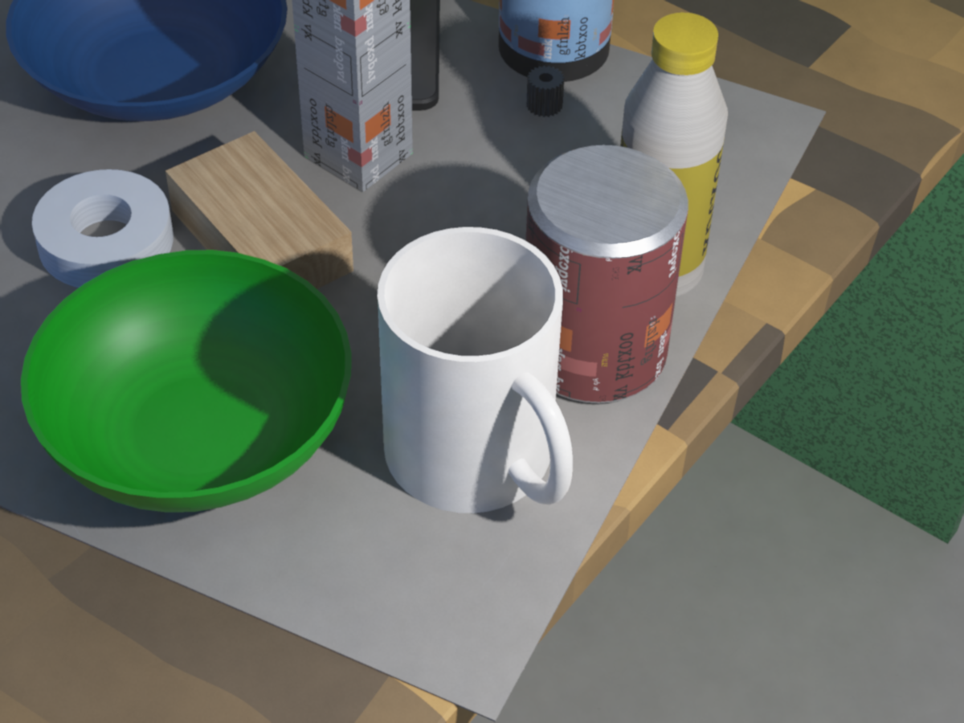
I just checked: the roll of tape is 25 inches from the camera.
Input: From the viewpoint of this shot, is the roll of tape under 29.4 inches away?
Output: Yep.
